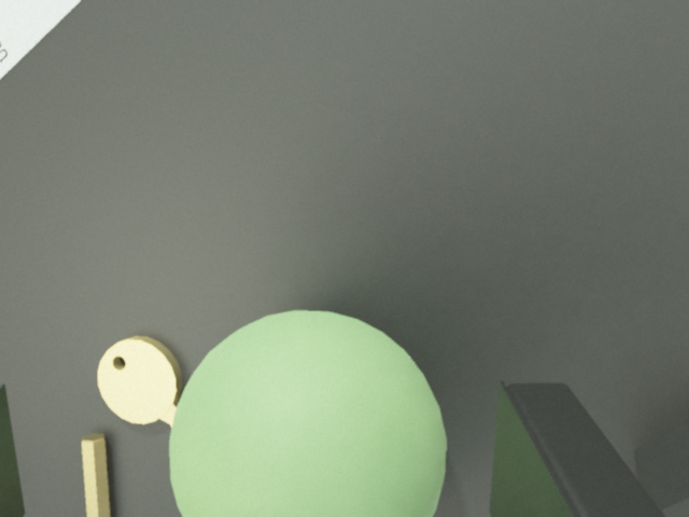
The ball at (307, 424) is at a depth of 11.7 cm.
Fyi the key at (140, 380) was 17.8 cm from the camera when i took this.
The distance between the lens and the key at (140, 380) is 17.8 cm.
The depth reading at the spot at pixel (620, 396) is 15.6 cm.
